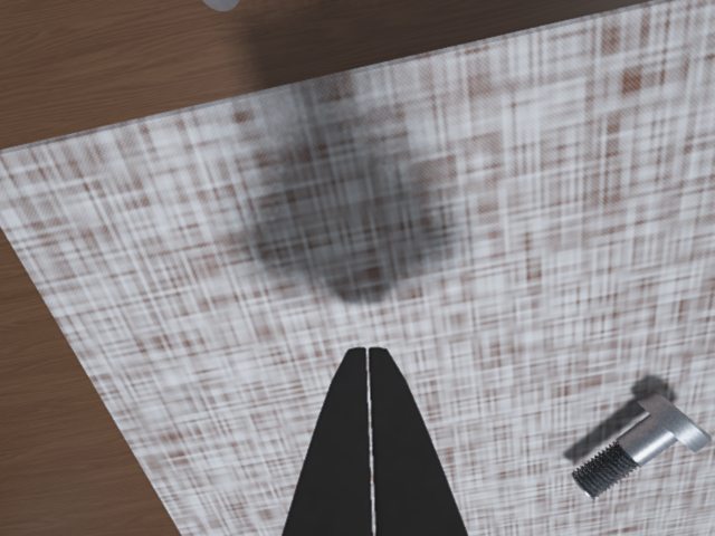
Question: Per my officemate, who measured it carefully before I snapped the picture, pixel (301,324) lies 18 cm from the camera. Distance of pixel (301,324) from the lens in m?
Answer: 0.18

